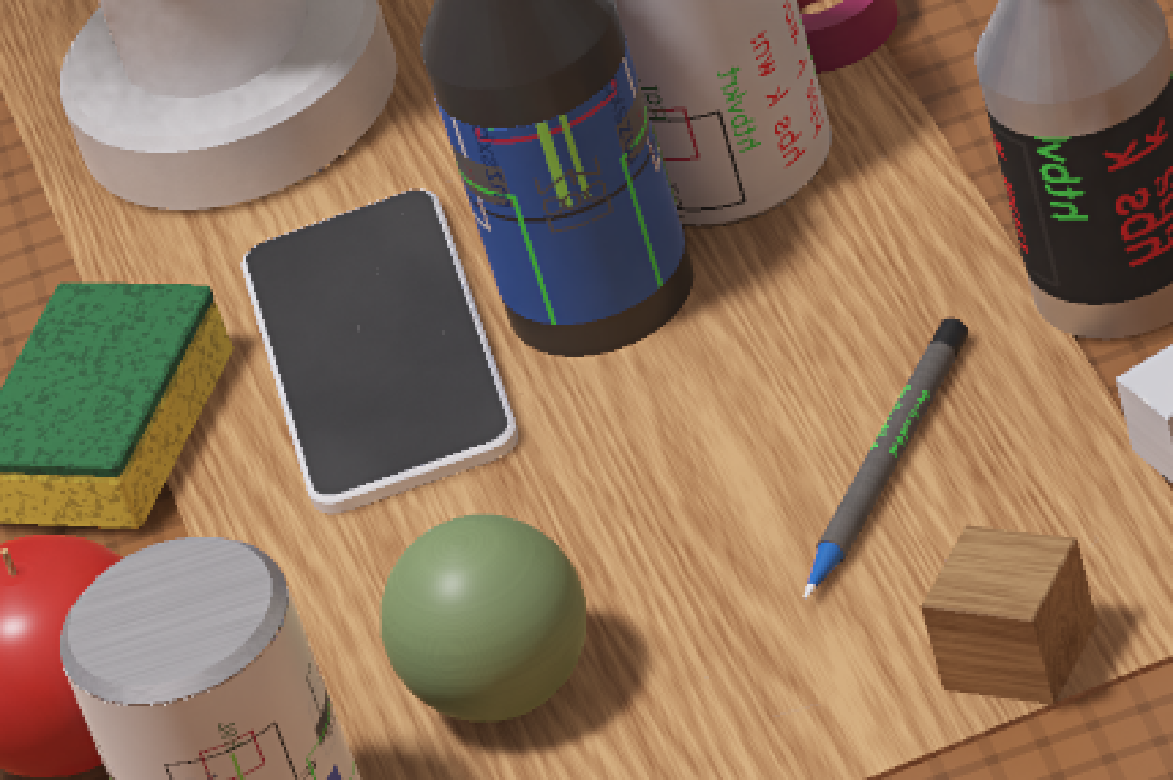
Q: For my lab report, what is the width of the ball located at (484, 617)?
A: Just about 0.06 m.
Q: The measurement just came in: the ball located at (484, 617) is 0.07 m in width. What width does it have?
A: According to the information above, 0.07 m.
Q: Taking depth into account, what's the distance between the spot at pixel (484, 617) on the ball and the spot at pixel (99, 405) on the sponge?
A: It comes to 0.25 m.
